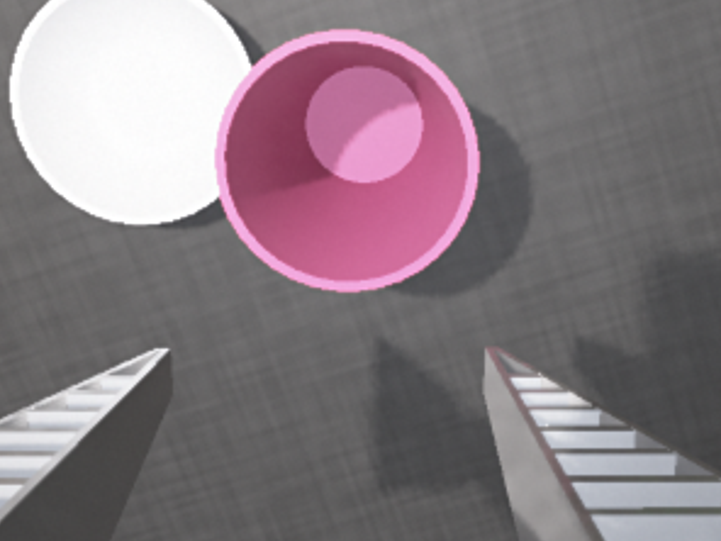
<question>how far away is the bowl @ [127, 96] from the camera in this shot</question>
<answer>~30 cm.</answer>
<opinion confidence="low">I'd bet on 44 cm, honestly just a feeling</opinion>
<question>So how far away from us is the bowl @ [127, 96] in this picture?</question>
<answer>~30 cm.</answer>
